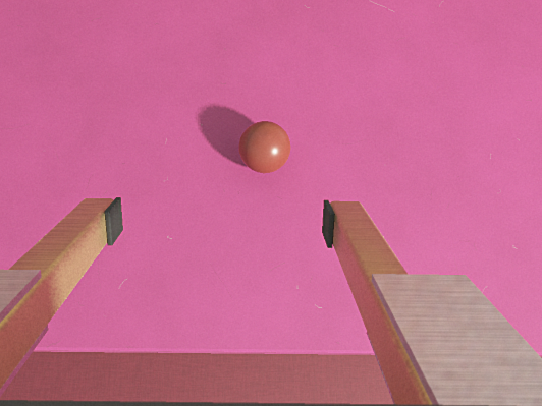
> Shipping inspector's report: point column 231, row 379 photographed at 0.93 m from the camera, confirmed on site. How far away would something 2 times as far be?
1.86 m
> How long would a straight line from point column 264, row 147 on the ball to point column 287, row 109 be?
About 0.065 m
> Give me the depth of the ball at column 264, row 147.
About 0.333 m
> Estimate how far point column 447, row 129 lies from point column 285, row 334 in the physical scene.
About 0.205 m
